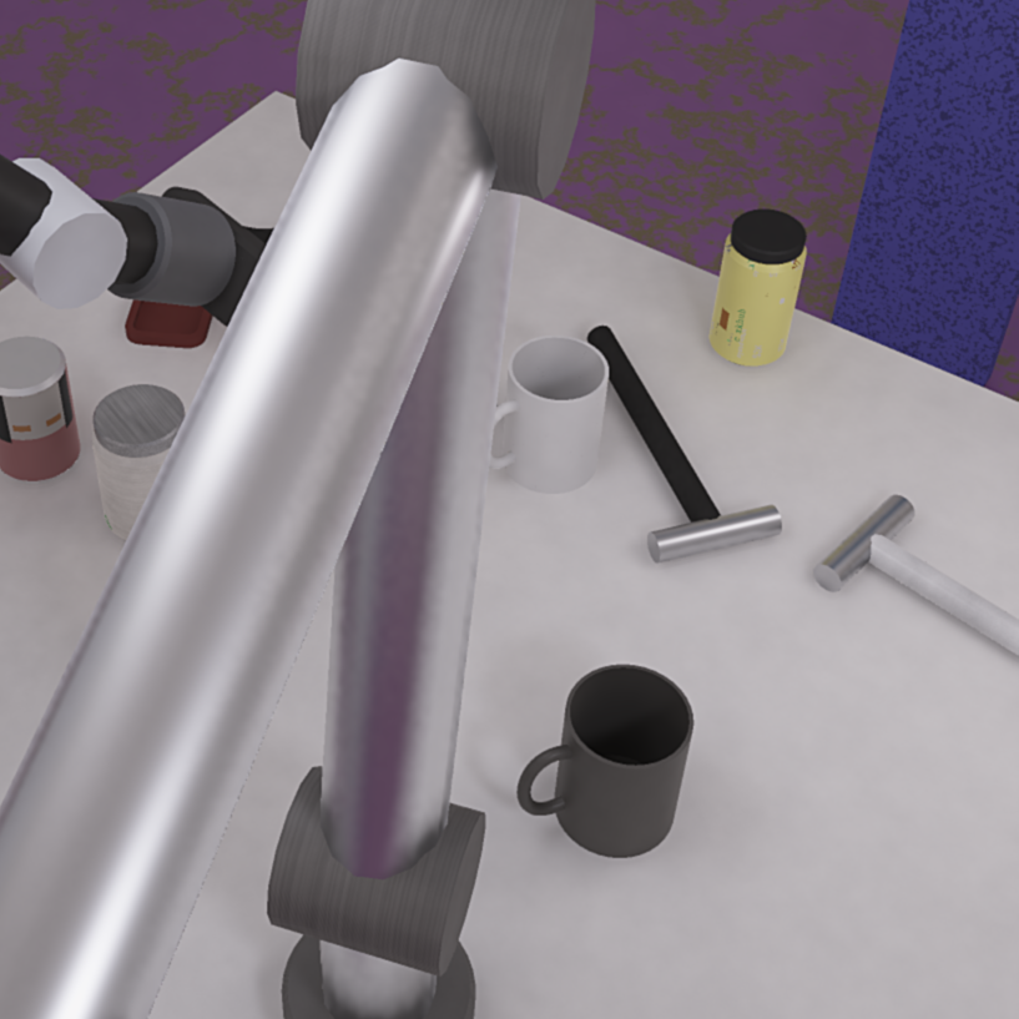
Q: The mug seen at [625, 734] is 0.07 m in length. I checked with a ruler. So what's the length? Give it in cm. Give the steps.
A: Physical size ≈ 7.0 cm (your figure)
So the length is 7.0 cm.
